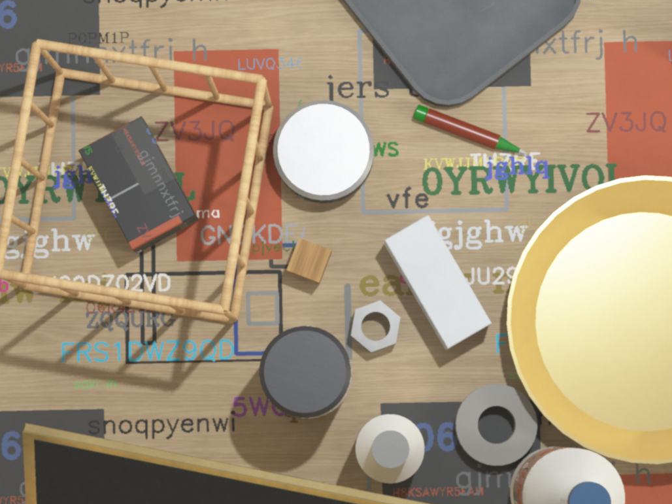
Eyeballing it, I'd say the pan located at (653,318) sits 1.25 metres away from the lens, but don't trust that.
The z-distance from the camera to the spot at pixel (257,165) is 1.98 metres.
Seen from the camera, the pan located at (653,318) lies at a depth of 1.98 metres.
